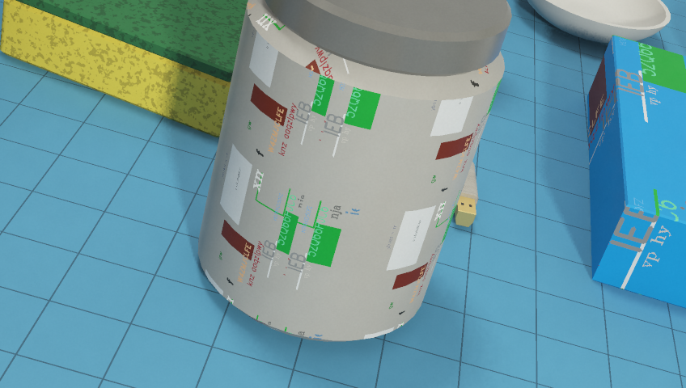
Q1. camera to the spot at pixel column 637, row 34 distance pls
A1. 66 cm

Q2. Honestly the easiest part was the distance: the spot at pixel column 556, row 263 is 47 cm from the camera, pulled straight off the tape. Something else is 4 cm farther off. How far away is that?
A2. 51 cm

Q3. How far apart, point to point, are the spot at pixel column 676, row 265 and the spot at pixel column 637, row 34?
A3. 25 cm

